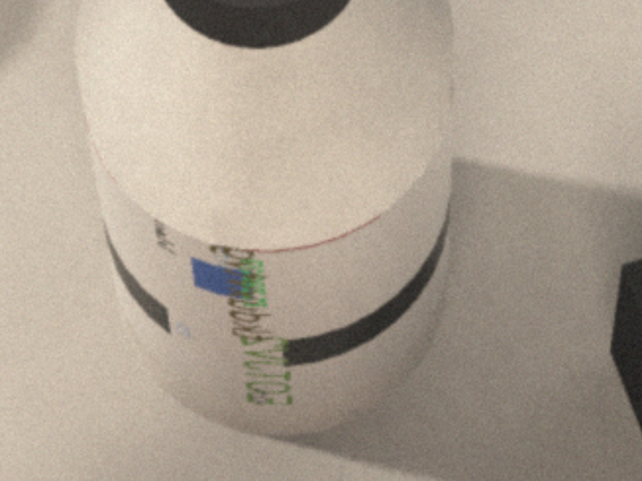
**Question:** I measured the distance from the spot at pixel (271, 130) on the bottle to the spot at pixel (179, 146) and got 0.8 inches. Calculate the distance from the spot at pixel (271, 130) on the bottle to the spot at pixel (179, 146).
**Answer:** I get 0.8 inches.

